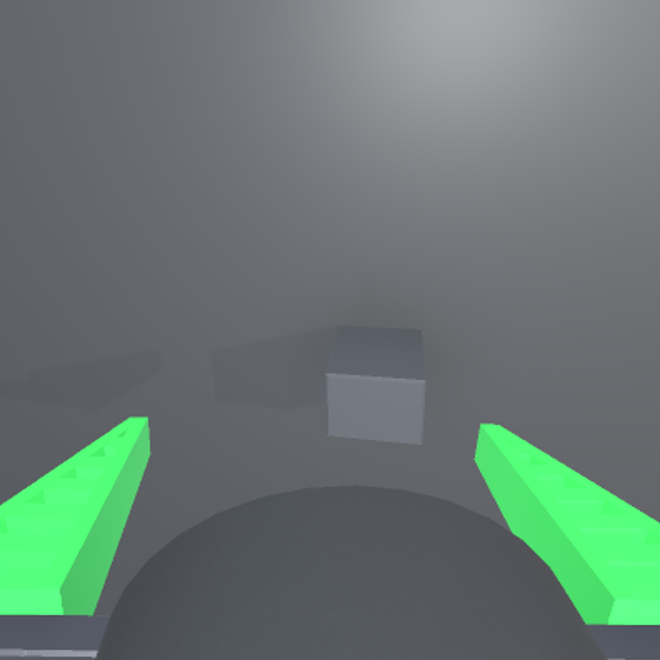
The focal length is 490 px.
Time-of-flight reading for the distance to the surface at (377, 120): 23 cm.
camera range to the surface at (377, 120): 23 cm
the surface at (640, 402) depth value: 28 cm
